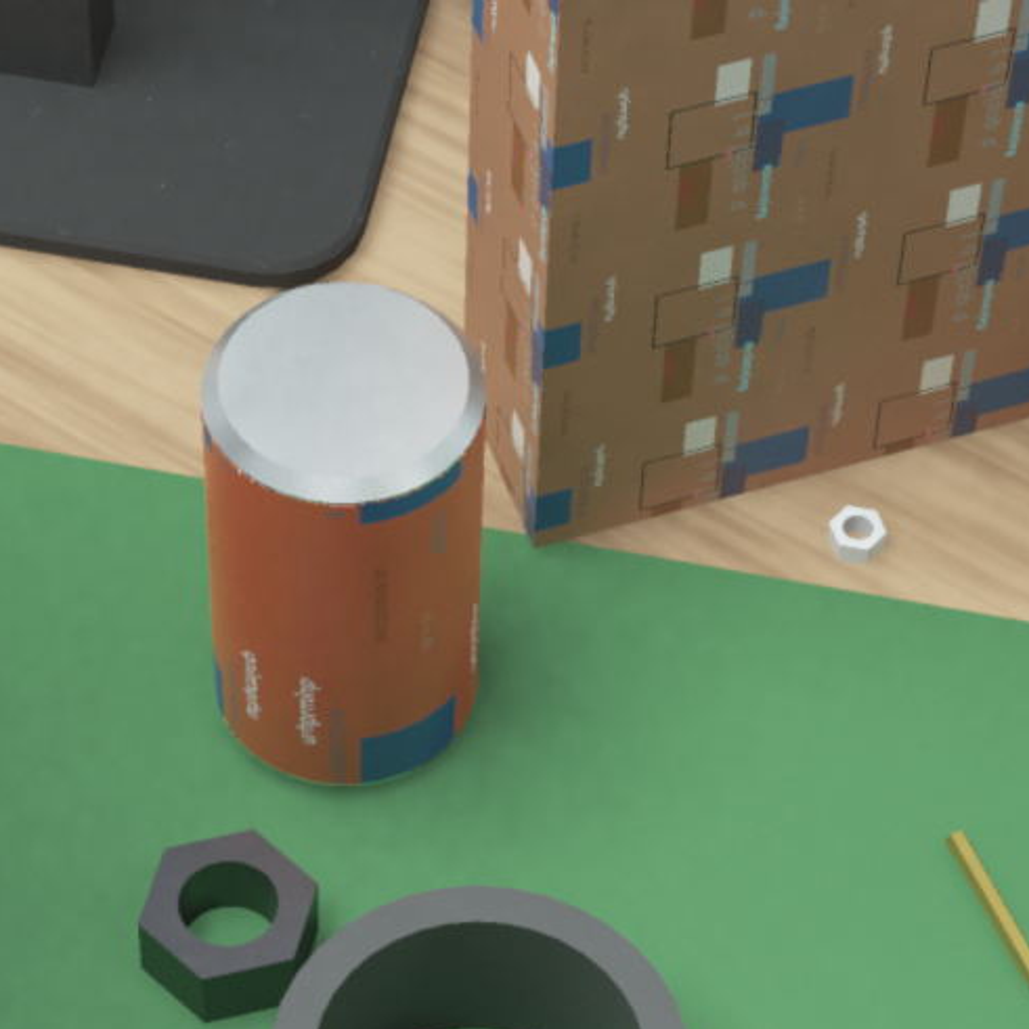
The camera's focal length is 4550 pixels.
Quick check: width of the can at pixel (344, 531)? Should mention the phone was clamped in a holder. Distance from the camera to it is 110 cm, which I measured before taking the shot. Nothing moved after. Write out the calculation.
Distance from the camera = 110.0 cm (as stated)
Opposite edges: (208, 534), (480, 534)
Apparent span = 480 - 208 = 272 px
True span = distance from the camera · apparent span / focal length = 110.0 · 272 / 4550 = 6.6 cm
